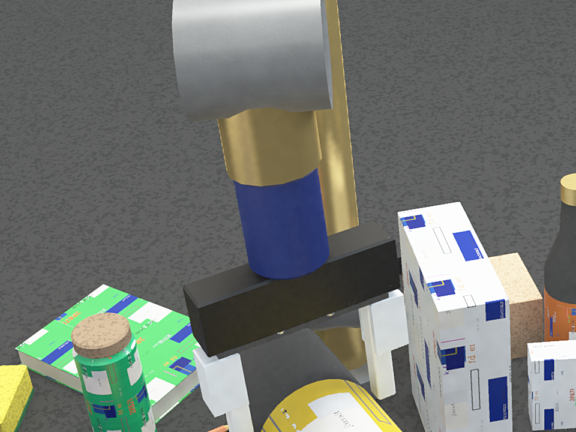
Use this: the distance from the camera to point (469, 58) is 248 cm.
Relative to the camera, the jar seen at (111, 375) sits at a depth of 144.9 cm.
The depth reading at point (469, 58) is 248 cm.
